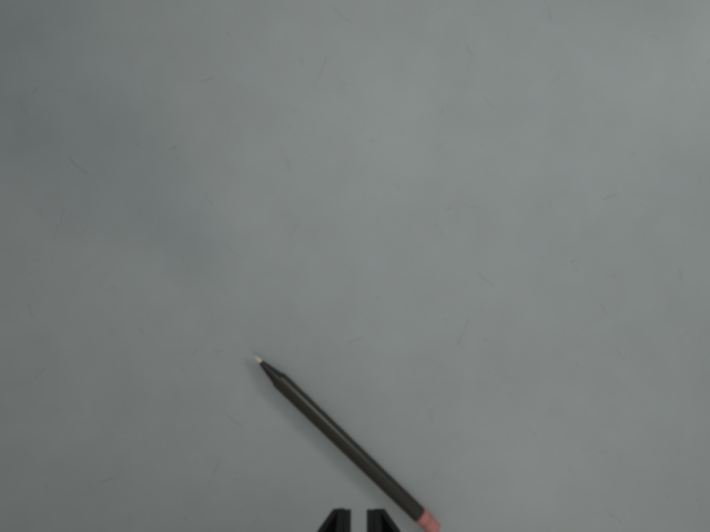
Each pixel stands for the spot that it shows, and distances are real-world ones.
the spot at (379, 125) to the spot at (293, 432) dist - 171 millimetres
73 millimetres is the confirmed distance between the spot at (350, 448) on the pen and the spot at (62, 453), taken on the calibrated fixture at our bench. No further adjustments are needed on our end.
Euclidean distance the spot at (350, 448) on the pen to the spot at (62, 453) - 73 millimetres
